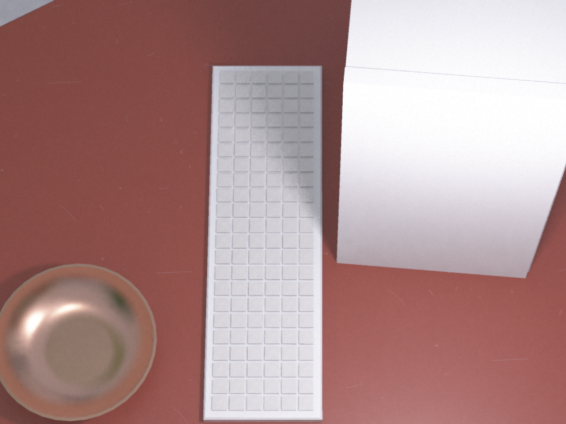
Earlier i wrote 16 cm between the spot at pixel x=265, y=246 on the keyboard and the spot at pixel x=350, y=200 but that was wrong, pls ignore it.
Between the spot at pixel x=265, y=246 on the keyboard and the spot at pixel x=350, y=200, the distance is 20 cm.
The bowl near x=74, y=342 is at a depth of 186 cm.
